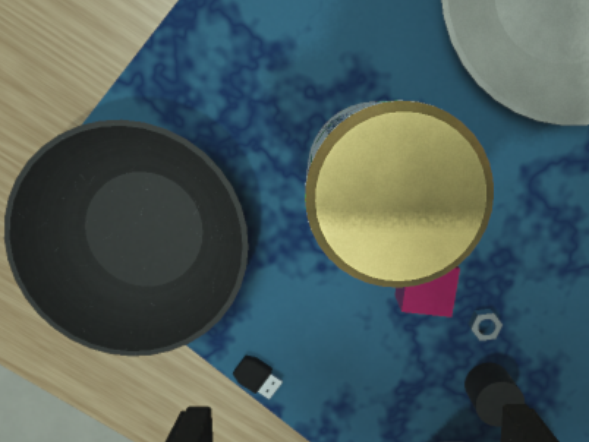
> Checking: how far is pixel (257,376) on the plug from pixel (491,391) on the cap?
about 13.7cm
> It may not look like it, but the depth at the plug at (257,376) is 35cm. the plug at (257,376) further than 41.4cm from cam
no
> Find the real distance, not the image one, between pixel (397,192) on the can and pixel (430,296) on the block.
about 11.3cm
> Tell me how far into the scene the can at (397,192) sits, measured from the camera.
about 22.3cm
